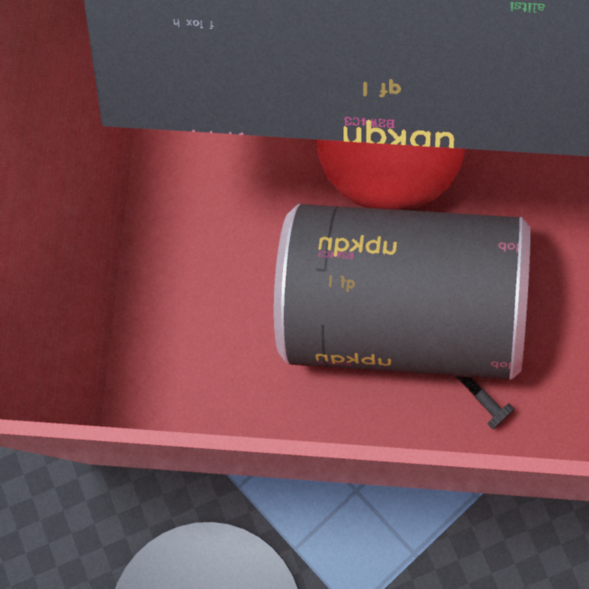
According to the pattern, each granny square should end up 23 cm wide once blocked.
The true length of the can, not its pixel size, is 11 cm.
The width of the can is 7 cm.
